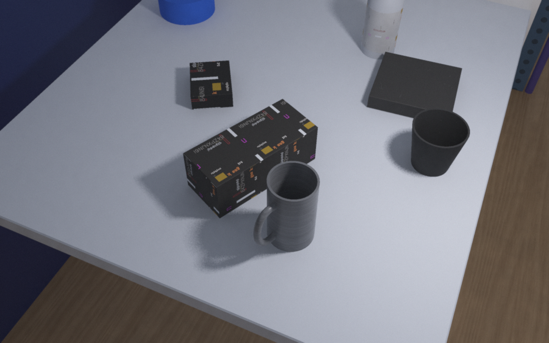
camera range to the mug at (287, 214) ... 28.4 inches
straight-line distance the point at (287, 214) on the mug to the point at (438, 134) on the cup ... 12.3 inches
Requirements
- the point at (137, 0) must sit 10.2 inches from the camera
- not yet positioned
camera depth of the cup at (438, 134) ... 35.1 inches
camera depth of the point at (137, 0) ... 60.2 inches
